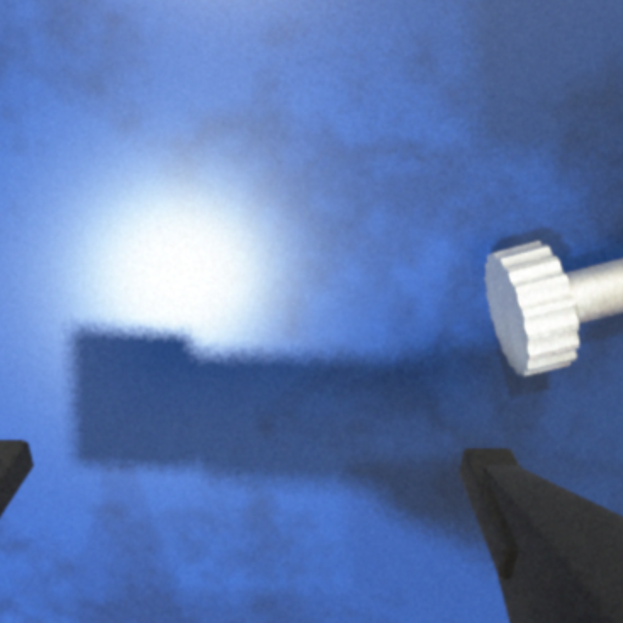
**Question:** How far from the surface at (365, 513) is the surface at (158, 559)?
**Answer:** 2.5 inches

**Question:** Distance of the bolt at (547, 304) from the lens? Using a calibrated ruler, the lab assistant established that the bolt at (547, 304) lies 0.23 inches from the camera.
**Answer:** About 4.6 inches, going by the photo. Is 0.23 inches a typo?

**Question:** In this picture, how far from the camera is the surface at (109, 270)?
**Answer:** 5.7 inches

